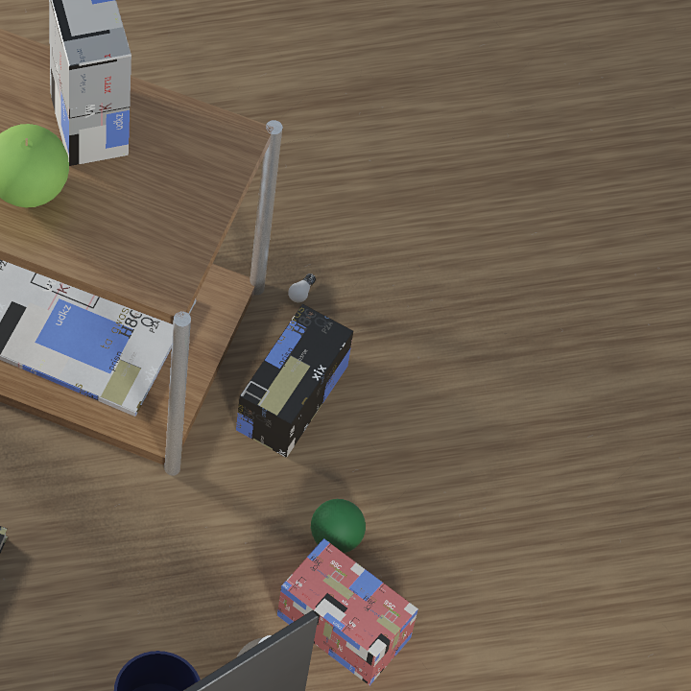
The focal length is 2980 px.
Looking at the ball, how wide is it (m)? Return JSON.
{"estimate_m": 0.05}
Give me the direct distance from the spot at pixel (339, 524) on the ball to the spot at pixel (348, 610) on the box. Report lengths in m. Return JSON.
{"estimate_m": 0.11}
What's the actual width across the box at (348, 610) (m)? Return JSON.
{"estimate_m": 0.13}
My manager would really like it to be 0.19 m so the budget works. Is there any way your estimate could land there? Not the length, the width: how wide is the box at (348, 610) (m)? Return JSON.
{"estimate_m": 0.13}
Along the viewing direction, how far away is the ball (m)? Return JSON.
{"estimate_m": 3.05}
